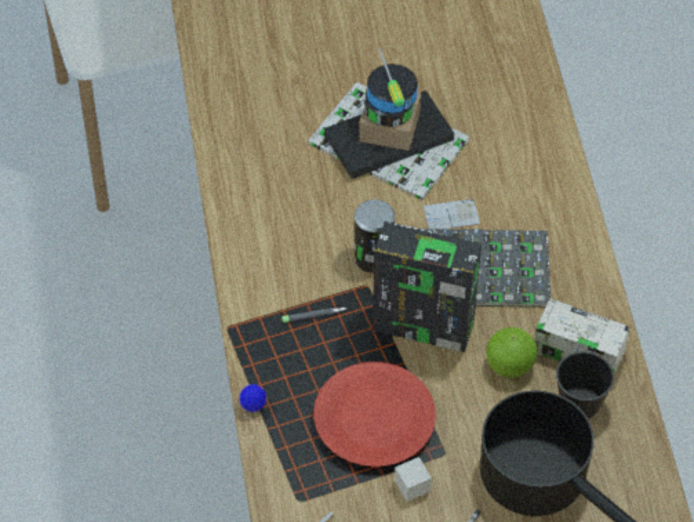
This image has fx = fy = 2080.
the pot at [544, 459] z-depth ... 322 cm
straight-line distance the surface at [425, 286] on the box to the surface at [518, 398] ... 22 cm
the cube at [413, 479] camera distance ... 315 cm
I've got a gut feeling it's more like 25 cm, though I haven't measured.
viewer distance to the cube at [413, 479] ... 315 cm
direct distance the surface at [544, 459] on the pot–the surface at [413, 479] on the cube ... 22 cm
